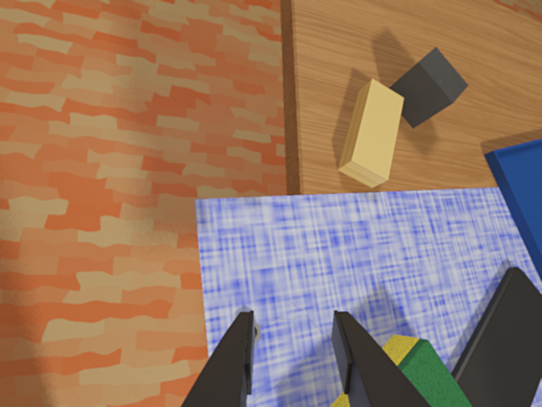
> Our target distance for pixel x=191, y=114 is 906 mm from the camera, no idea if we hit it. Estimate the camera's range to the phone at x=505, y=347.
Roughly 252 mm.
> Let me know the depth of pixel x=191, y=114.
Roughly 981 mm.
